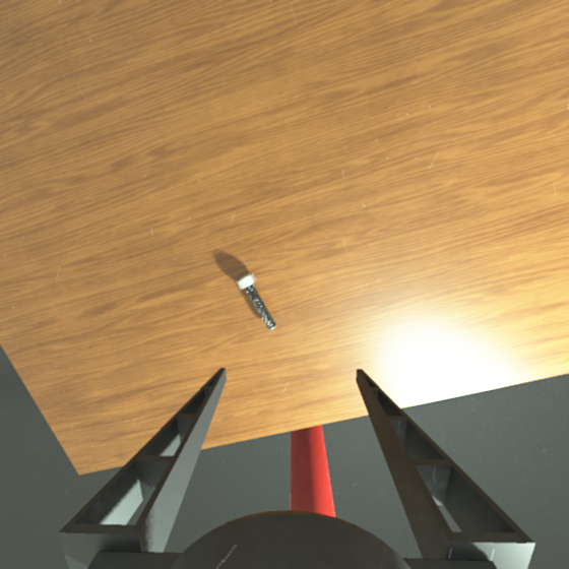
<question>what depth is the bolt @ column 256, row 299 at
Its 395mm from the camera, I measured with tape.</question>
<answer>395mm.</answer>
